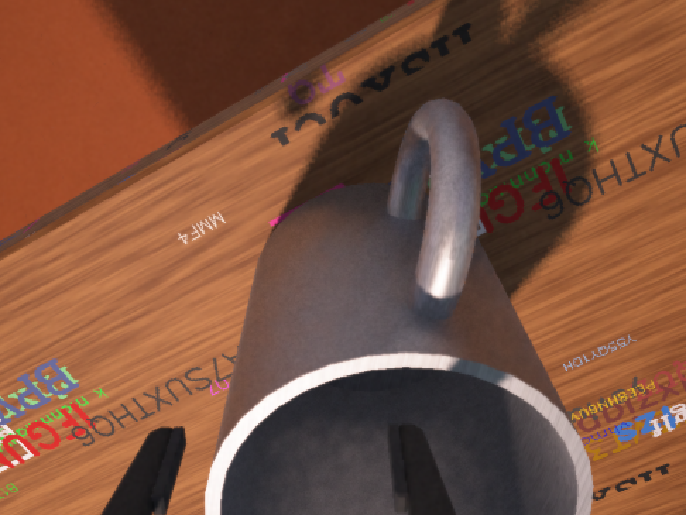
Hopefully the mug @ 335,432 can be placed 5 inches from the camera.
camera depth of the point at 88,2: 37 inches.
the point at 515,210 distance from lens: 8 inches.
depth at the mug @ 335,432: 8 inches.
